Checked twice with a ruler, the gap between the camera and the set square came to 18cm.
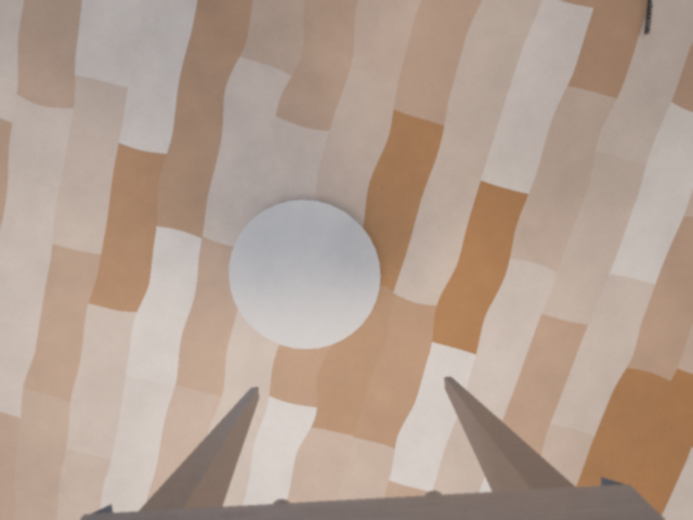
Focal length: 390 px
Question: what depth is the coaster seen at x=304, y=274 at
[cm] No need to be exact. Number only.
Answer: 26

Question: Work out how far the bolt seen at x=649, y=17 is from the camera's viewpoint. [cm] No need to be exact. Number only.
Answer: 23

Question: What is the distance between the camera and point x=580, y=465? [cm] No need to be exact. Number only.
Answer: 28

